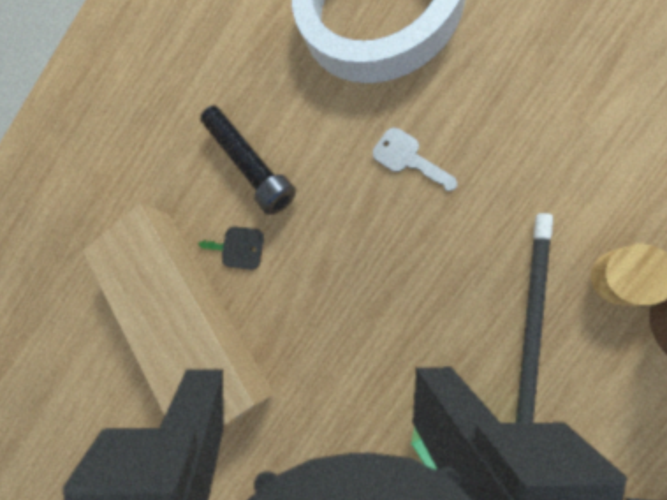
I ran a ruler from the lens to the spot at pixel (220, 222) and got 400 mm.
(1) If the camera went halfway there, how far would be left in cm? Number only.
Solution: 20
